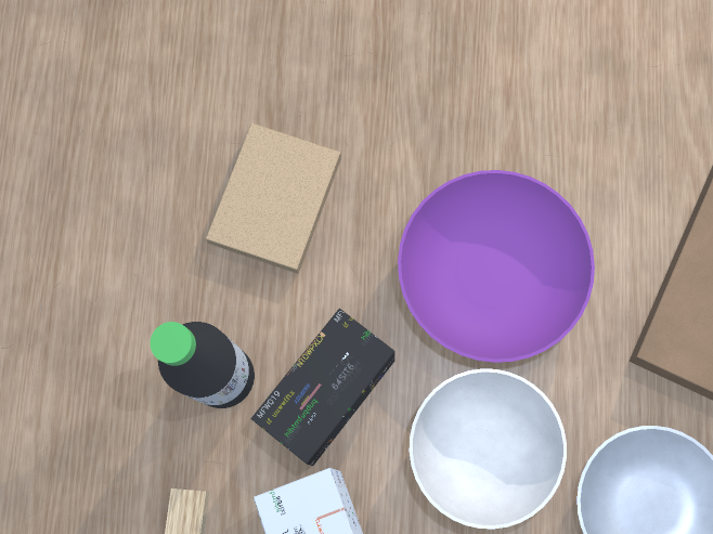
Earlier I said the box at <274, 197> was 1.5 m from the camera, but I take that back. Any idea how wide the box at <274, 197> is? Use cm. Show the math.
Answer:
Depth ≈ 99.5 cm
Edge pixels: (229, 180), (319, 214)
Apparent size = sqrt((319 - 229)^2 + (214 - 180)^2) = 96 px
Focal length ≈ 1040 px
True size = depth * apparent size / focal length = 99.5 * 96 / 1040 = 9.2 cm
